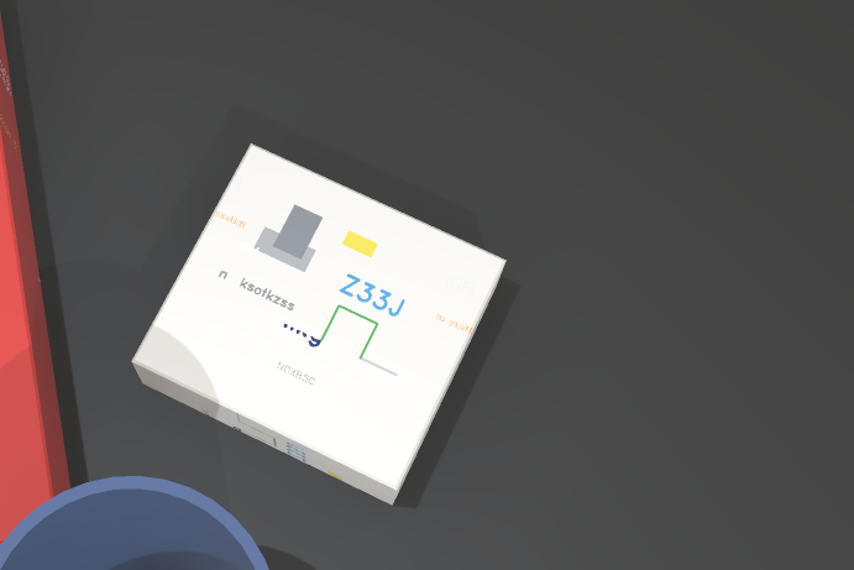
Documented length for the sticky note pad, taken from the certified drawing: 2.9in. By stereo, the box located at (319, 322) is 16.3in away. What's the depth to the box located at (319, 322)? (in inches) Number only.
16.3
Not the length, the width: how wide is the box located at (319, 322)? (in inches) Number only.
3.3
